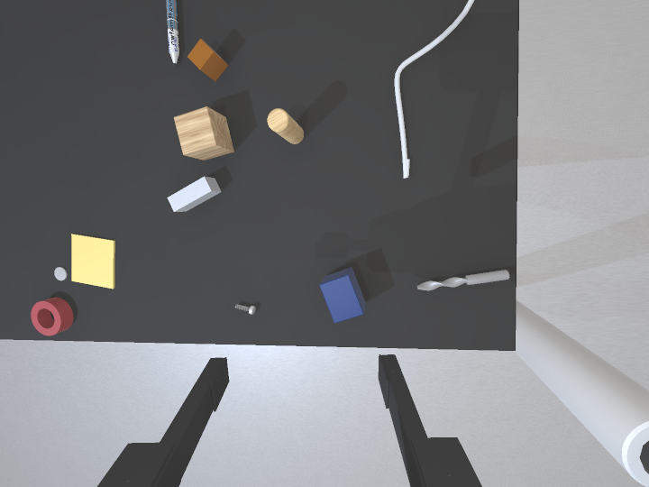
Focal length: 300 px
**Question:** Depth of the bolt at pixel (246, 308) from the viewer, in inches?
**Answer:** 15.9

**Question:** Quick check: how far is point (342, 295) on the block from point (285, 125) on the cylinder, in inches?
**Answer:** 7.6

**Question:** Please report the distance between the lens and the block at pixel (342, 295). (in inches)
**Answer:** 13.4

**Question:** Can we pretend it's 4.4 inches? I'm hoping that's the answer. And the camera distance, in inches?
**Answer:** 13.4

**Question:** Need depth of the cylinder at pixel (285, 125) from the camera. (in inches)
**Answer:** 12

